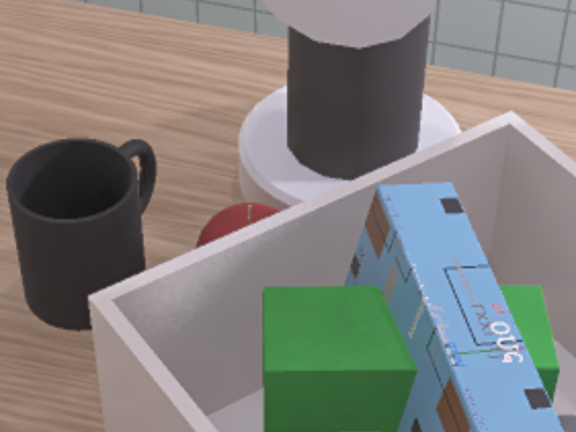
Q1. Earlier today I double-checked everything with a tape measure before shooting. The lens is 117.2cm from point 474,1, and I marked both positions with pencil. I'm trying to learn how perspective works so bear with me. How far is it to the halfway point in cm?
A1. 58.6

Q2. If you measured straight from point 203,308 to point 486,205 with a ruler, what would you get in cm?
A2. 18.8

